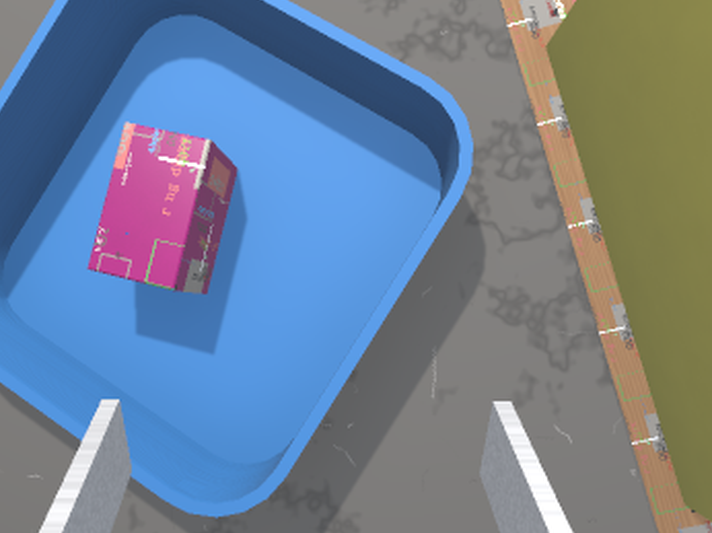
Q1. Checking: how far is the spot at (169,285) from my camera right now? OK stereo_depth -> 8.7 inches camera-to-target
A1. 8.7 inches

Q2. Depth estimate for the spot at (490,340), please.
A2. ~10.5 inches

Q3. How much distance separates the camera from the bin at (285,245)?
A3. ~10.6 inches

